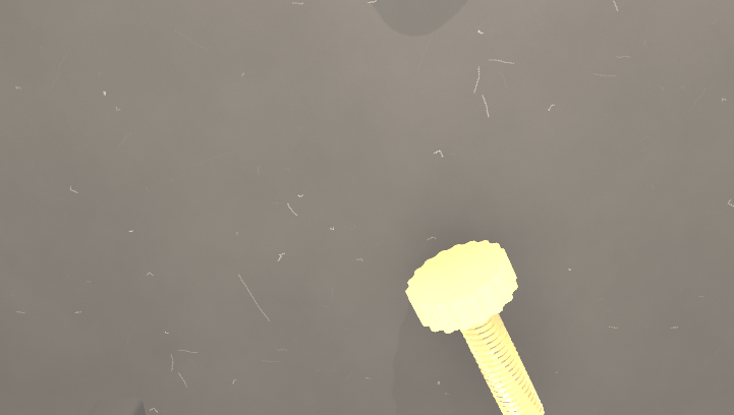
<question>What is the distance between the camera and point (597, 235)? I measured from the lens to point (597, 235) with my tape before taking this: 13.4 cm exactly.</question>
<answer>13.4 cm</answer>
